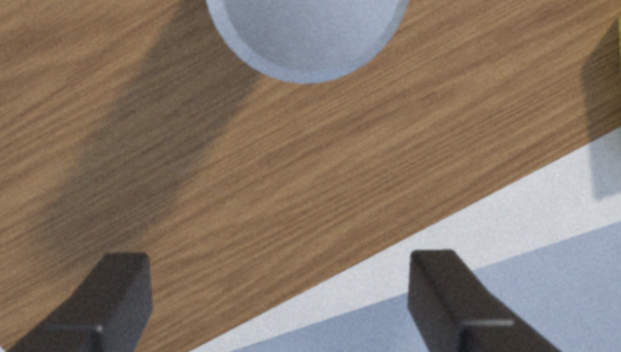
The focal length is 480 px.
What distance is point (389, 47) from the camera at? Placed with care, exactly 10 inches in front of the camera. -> 10 inches
